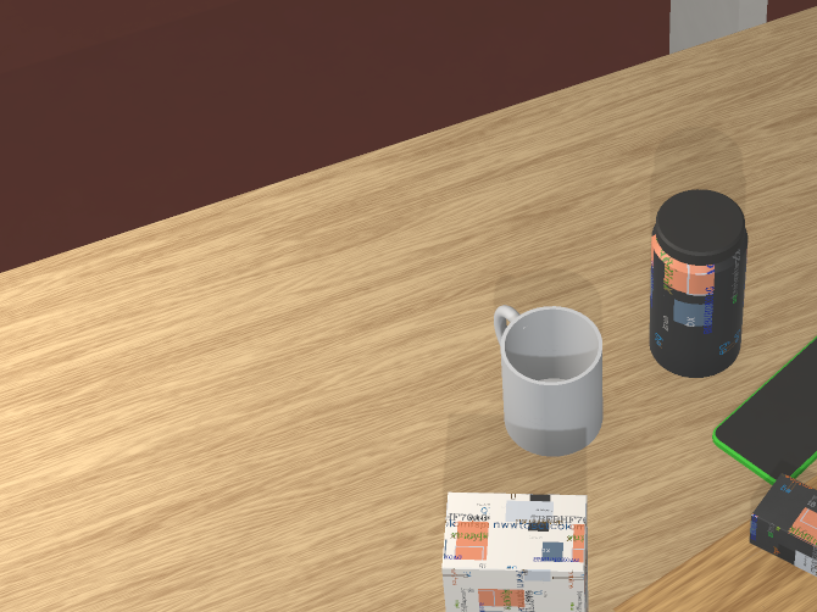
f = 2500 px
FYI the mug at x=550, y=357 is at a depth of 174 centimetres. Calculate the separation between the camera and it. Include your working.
Depth ≈ 174.0 cm (given)
Answer: 174.0 cm
